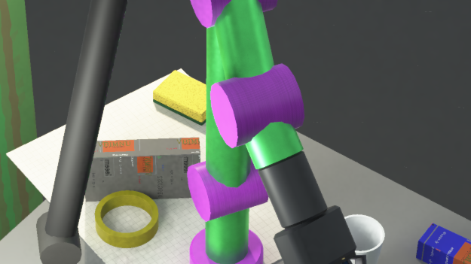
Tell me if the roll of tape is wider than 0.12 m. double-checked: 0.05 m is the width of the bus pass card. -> no
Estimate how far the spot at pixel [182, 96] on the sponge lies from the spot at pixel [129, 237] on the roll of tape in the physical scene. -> 0.3 m
